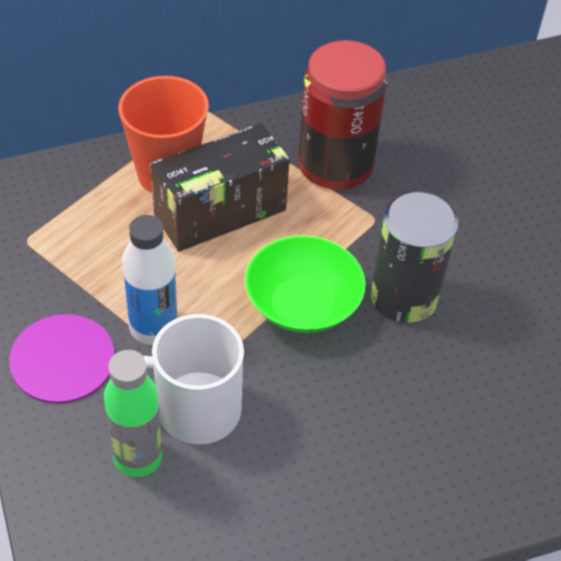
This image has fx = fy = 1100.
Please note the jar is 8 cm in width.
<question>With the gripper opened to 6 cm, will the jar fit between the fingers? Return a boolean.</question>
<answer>false</answer>
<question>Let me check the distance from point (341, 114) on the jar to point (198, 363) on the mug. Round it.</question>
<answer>29 cm</answer>
